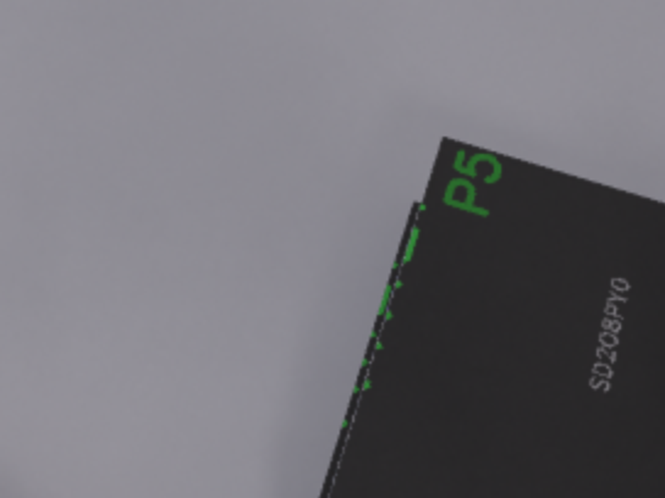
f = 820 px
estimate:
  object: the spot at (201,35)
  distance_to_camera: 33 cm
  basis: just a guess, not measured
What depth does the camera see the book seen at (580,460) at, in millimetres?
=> 178
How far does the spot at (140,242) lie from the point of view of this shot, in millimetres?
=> 222
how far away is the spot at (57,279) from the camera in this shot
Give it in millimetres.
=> 213
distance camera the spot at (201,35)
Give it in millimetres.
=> 259
